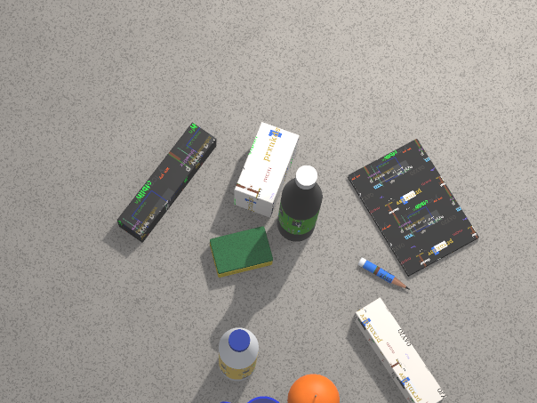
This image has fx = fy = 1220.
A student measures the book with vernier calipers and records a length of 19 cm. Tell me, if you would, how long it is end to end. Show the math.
Real size = 19.0 cm (from the question)
So the length is 19.0 cm.
